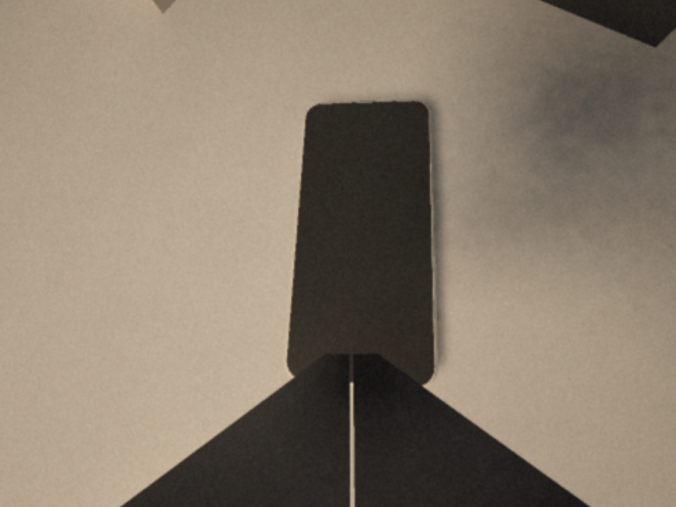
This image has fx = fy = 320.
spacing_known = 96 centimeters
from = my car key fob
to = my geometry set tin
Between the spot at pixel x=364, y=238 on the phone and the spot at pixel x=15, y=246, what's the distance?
It's about 21.7 centimeters.
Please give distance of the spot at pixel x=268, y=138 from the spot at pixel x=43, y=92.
Estimated: 17.2 centimeters.
